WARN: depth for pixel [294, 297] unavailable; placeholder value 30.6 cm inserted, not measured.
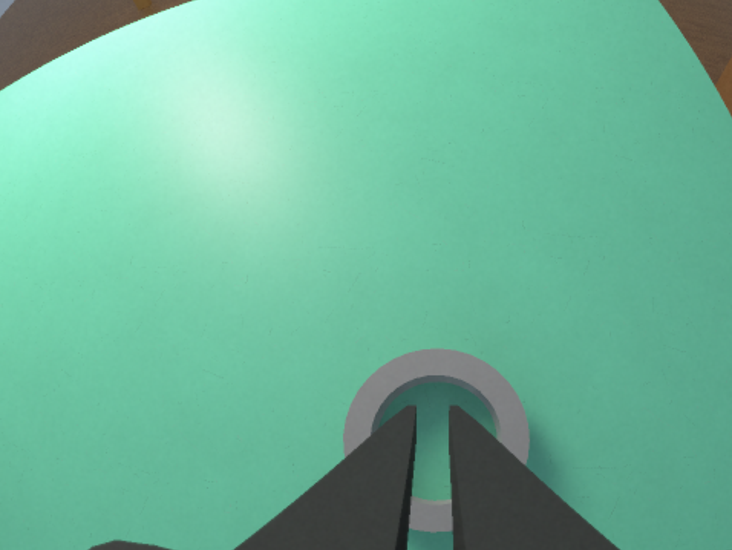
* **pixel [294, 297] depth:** 31.2 cm
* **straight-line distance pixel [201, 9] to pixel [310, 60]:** 26.3 cm
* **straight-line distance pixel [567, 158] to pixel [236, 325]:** 28.9 cm
